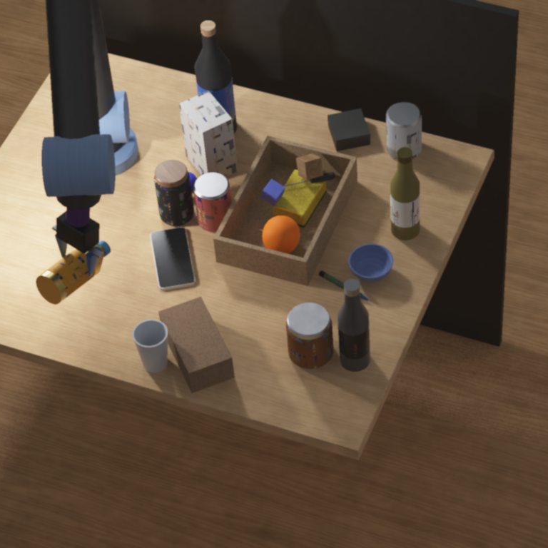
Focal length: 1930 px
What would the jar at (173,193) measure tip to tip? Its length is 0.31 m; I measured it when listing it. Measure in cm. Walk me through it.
Actual size = 31.0 cm (your figure)
So the length is 31.0 cm.
